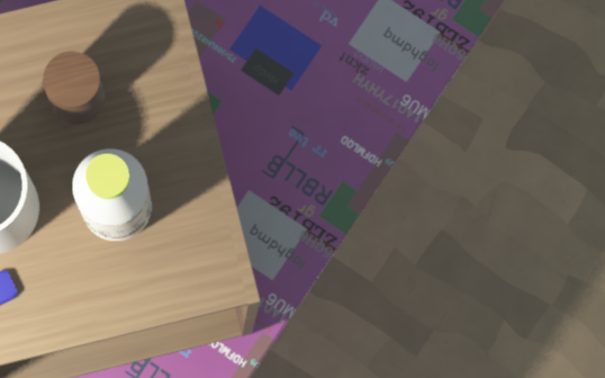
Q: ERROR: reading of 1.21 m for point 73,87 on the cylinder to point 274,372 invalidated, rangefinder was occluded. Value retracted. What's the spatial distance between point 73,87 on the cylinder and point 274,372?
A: Estimated: 1.12 m.
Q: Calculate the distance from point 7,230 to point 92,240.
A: Straight line: 0.11 m.
